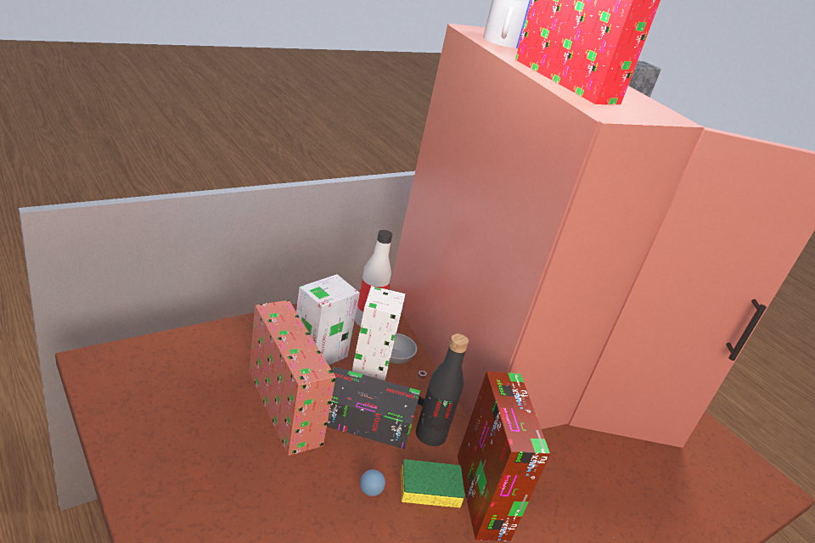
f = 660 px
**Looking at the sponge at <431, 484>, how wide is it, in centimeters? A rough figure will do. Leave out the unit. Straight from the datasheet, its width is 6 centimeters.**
6

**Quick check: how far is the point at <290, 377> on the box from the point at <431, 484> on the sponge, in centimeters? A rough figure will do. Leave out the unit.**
25

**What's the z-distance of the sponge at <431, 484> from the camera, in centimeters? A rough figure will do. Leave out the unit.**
93

